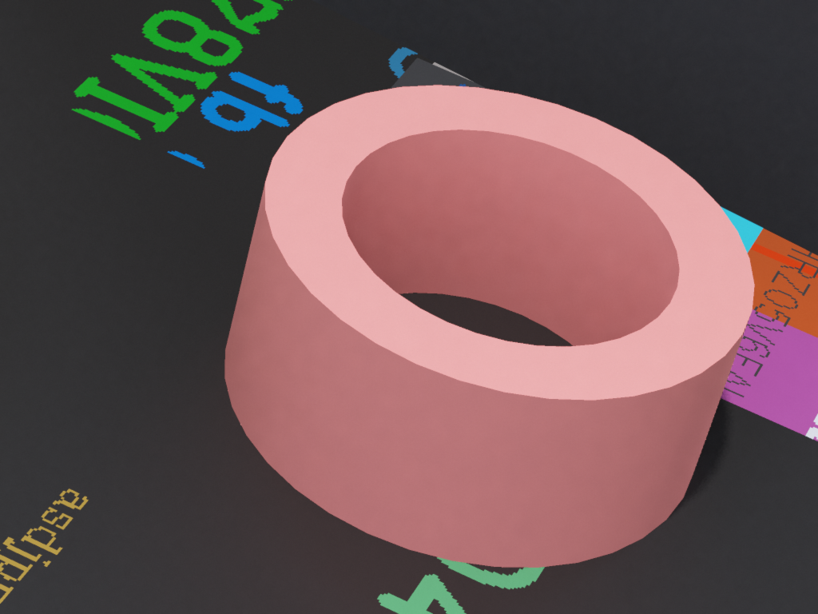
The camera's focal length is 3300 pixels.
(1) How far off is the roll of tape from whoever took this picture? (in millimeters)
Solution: Approx. 681 millimeters.
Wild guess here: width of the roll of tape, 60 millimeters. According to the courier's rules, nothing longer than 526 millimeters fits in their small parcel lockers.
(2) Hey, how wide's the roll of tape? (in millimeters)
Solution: Approx. 107 millimeters.
